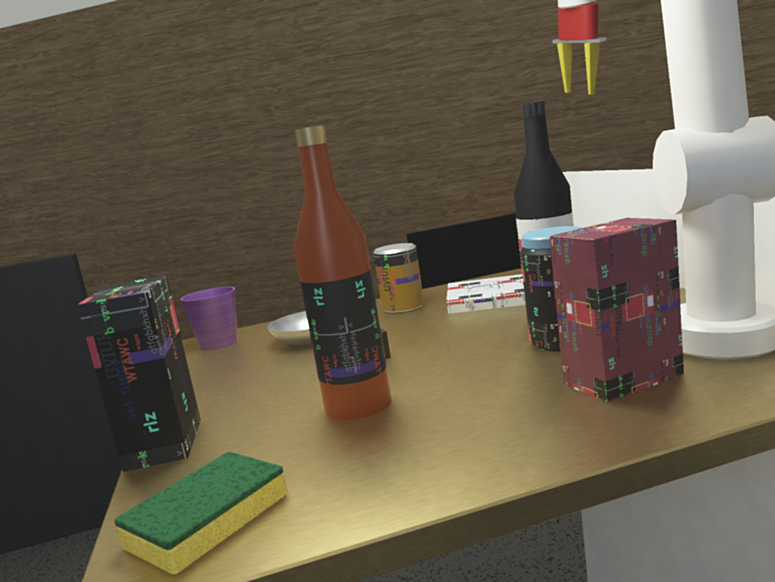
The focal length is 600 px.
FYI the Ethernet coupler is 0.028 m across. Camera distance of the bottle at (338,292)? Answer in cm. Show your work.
Actual size ≈ 7.4 cm
Opposite edges: (299, 278), (370, 266)
Size in the image = sqrt((370 - 299)^2 + (278 - 266)^2) = 72 px
Distance = focal length * actual size / size in the image = 600 * 7.4 / 72 = 61.7 cm
